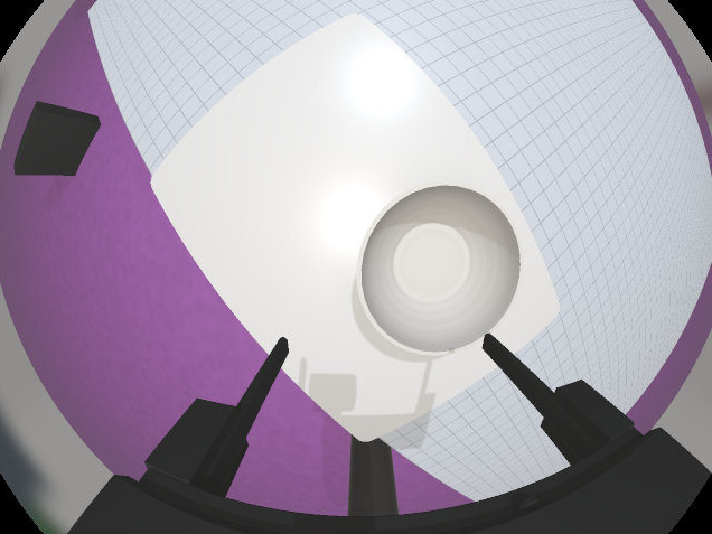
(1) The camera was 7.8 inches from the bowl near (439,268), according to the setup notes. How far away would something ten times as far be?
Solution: 78 inches
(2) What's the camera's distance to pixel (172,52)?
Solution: 6.3 inches
